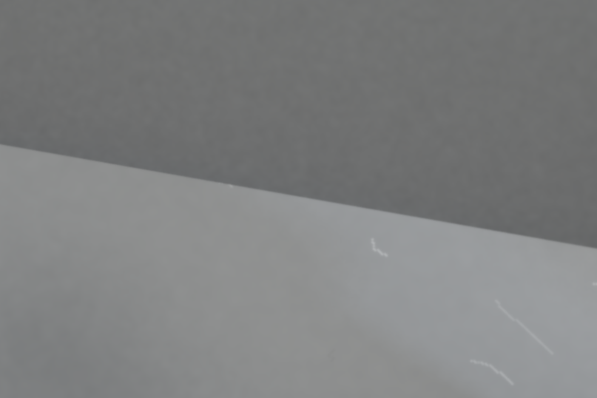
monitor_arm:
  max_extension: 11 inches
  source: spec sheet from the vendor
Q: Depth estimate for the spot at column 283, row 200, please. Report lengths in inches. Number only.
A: 21
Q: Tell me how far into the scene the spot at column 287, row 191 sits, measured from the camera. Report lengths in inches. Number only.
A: 9
